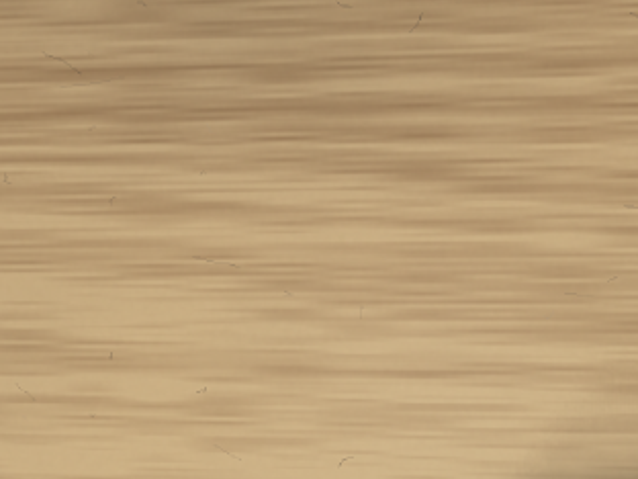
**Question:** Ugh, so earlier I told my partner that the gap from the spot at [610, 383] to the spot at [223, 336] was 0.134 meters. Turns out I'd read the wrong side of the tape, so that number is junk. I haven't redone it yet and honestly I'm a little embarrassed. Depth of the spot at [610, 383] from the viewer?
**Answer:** The depth is 0.283 meters.

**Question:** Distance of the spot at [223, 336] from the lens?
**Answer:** Close to 0.313 meters.

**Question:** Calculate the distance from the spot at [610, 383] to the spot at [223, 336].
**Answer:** Roughly 0.16 meters in a straight line.

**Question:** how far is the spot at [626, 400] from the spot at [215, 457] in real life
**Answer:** Approximately 0.172 meters.

